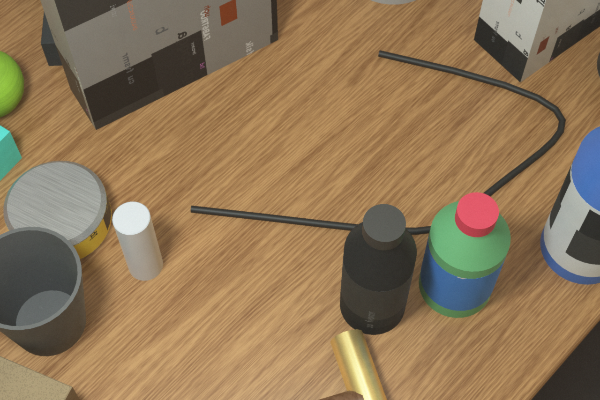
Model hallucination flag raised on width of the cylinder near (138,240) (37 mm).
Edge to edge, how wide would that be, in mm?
28
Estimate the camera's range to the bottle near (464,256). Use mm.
760
